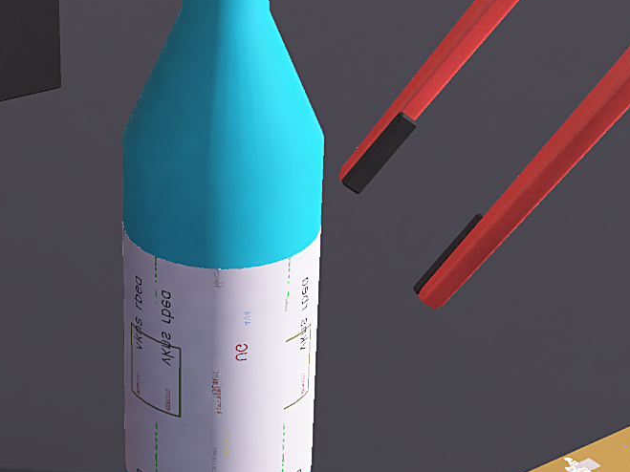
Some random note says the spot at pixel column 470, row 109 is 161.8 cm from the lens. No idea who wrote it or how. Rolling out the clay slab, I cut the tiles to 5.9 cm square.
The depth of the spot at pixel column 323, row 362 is 98.8 cm.
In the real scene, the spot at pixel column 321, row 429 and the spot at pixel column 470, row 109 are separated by 36.8 cm, point to point.
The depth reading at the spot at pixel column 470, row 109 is 125.3 cm.
